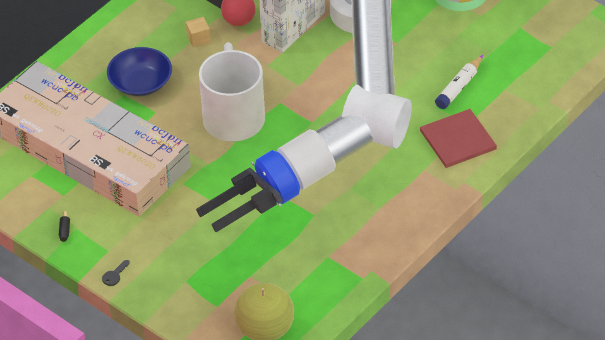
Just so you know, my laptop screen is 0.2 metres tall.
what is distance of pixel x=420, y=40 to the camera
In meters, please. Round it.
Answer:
3.1 metres
